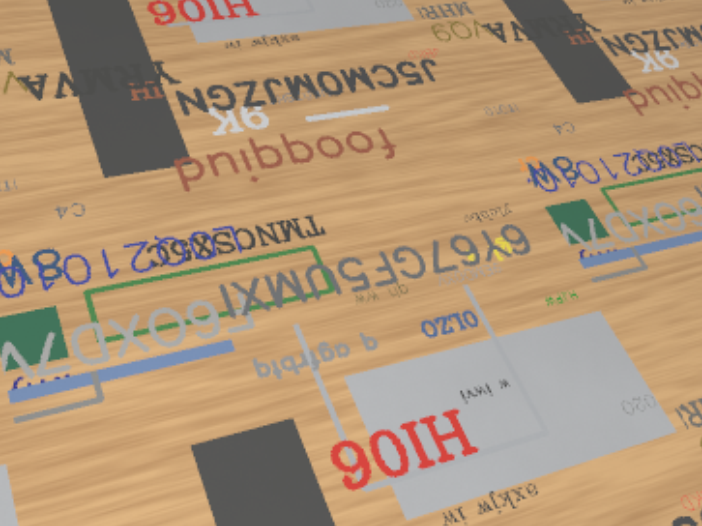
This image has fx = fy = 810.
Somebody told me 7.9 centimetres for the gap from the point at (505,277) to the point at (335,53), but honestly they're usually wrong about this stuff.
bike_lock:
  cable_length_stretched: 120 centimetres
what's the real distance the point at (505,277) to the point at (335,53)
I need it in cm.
13 centimetres
